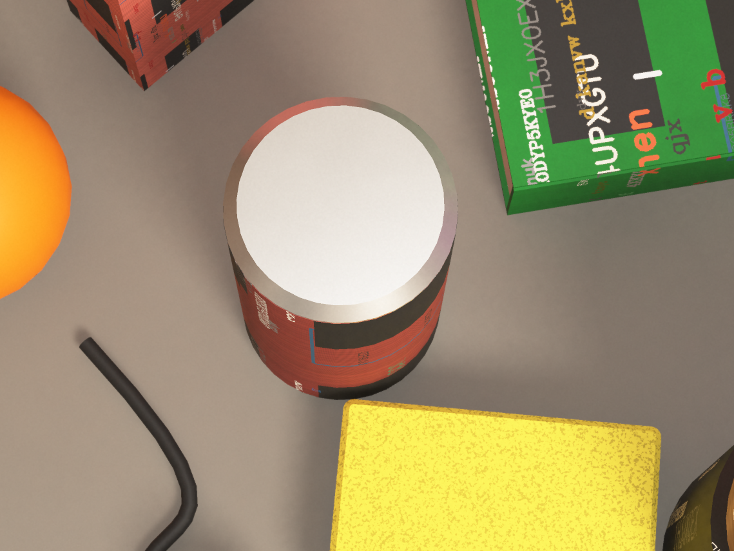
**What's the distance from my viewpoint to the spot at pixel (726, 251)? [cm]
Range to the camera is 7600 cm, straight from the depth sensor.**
Roughly 69 cm. The 7600 cm figure must have the wrong number or unit.

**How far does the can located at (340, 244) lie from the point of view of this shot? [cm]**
around 56 cm

